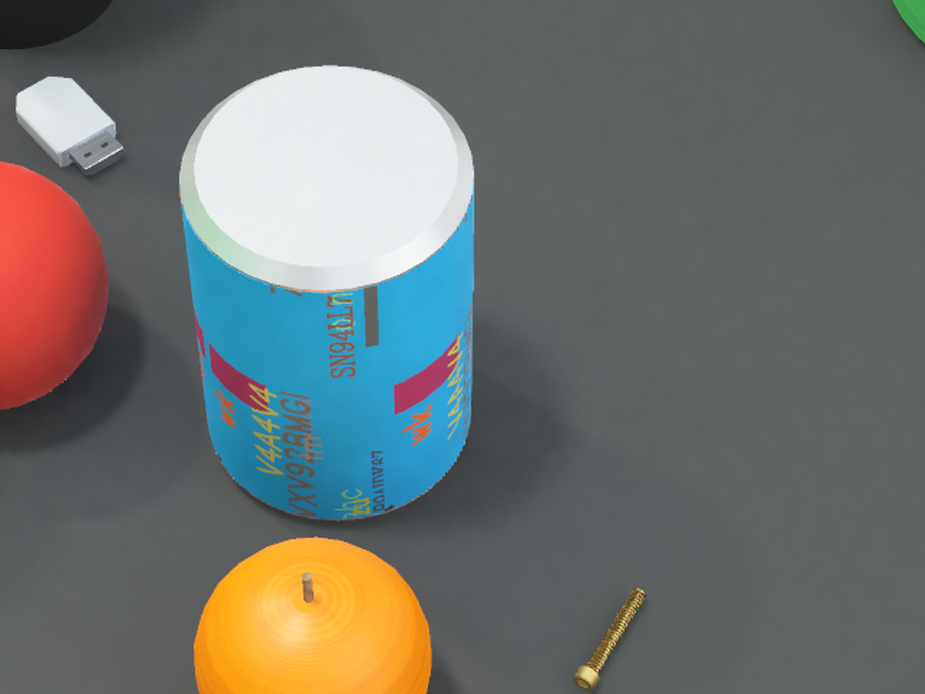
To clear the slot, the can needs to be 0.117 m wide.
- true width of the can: 0.072 m
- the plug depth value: 0.824 m
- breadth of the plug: 0.022 m
